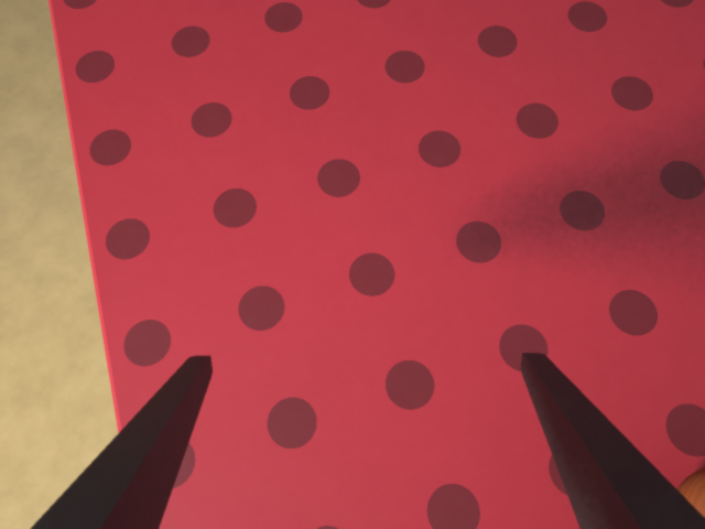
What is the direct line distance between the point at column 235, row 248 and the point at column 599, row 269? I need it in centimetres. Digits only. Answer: 13
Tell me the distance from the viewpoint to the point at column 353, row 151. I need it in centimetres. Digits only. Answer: 21.8
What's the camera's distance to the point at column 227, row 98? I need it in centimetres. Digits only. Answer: 22.7
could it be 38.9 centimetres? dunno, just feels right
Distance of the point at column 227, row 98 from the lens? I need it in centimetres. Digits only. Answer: 22.7
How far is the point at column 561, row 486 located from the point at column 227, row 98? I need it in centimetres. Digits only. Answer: 18.6
